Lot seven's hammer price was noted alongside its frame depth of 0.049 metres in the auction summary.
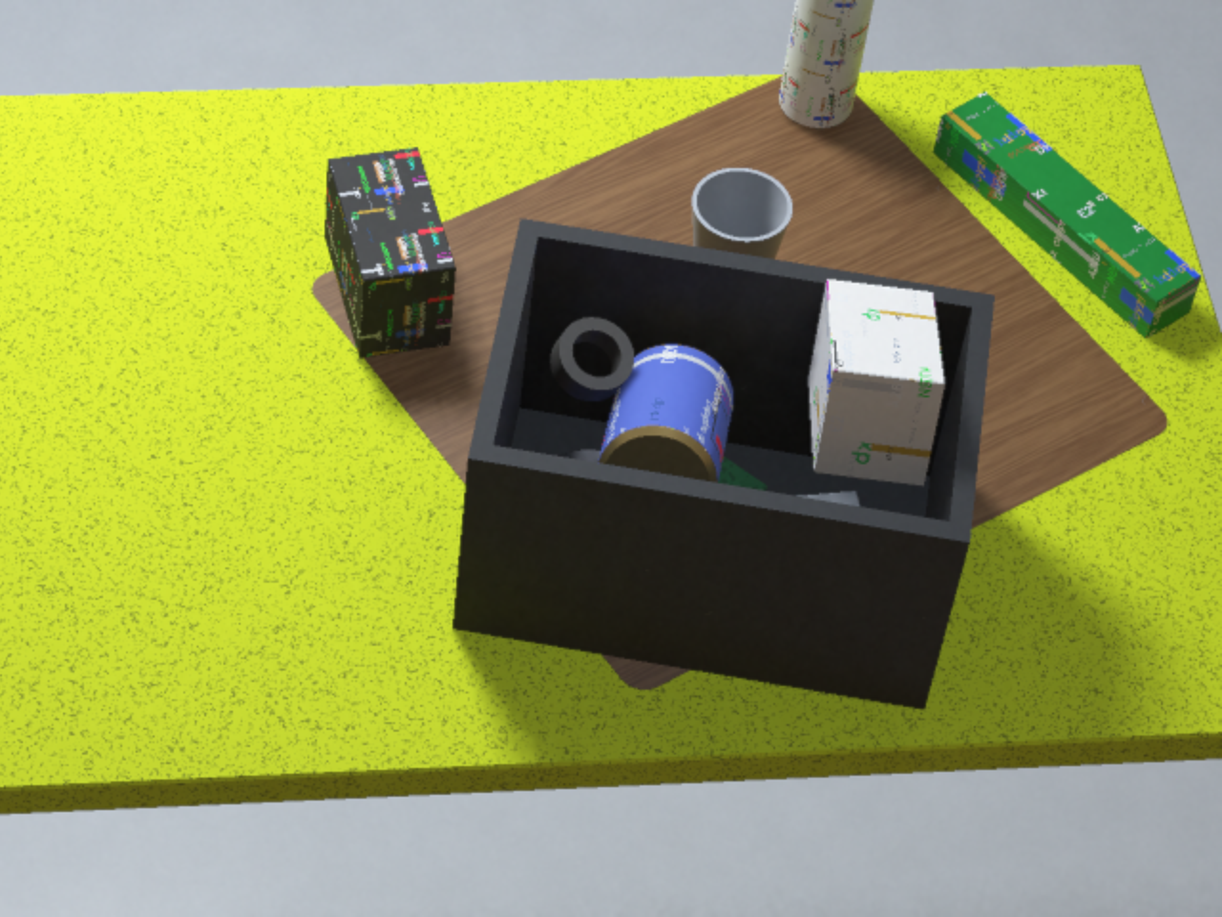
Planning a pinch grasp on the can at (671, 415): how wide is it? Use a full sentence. For the can at (671, 415), the width is 0.07 metres.
